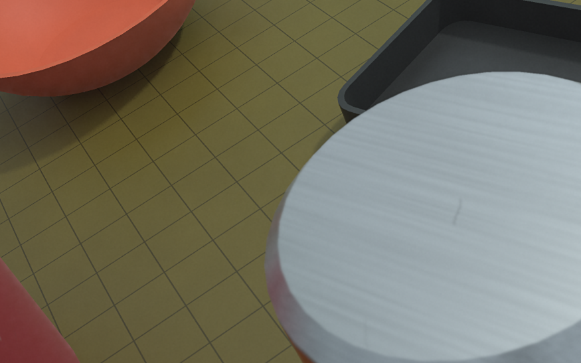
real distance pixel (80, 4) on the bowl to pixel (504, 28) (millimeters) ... 241
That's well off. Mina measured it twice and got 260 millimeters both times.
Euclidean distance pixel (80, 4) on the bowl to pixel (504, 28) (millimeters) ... 260
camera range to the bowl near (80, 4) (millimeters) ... 529
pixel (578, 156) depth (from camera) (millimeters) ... 163
